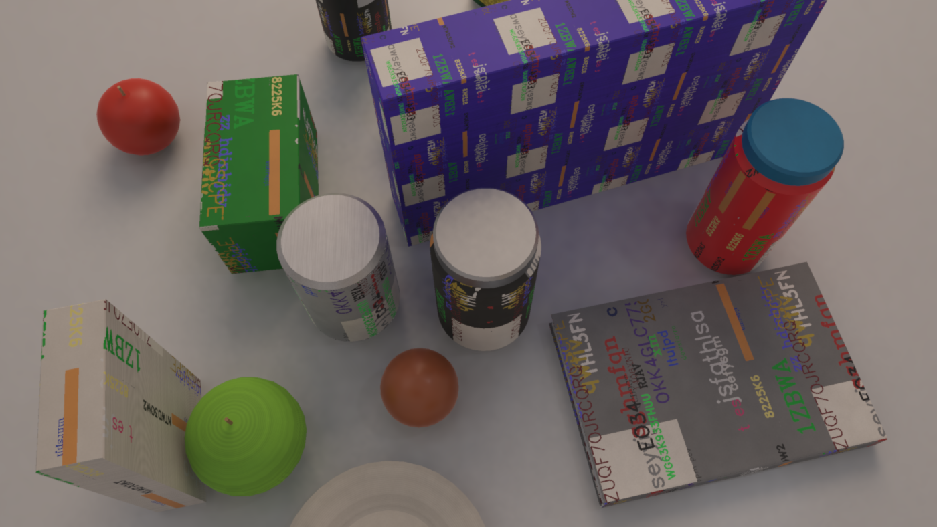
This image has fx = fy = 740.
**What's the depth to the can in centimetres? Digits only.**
48.8

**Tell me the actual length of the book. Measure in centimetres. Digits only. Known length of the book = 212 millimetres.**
21.2

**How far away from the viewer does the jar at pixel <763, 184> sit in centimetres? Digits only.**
48.6

